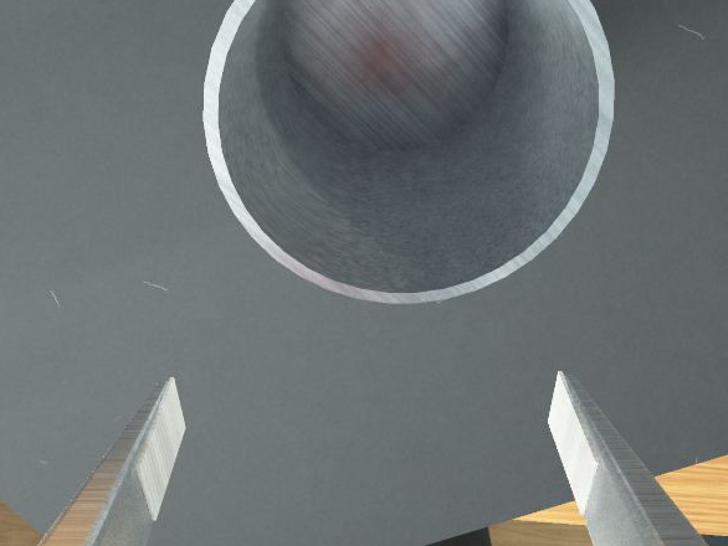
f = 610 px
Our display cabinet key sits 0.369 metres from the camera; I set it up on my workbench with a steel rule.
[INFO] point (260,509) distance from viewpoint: 0.346 metres
